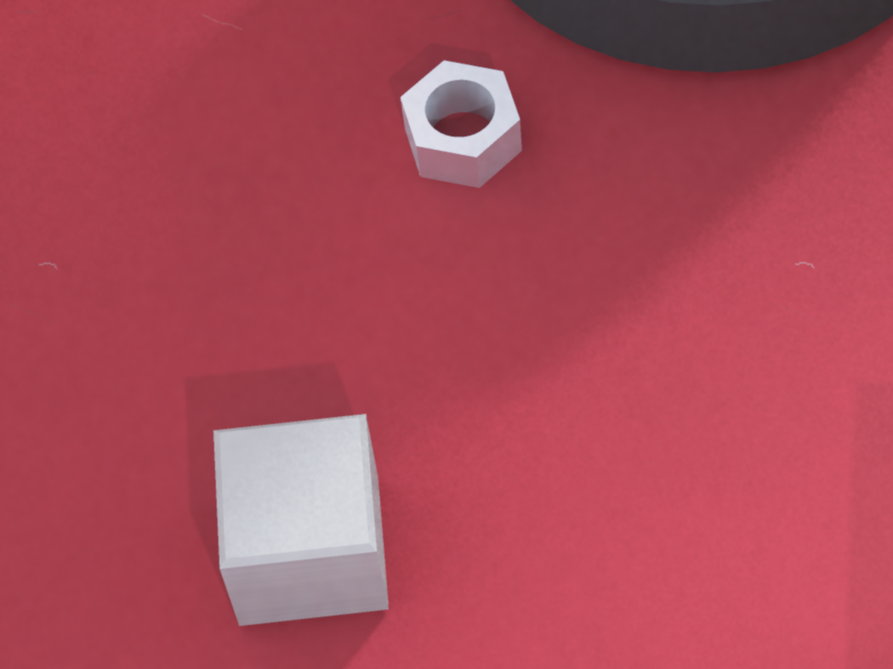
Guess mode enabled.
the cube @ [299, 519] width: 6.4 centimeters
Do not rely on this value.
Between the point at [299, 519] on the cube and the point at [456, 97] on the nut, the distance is 13.2 centimeters.
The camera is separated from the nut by 60.8 centimeters.
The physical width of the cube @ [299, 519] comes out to 3.4 centimeters.
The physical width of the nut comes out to 2.7 centimeters.
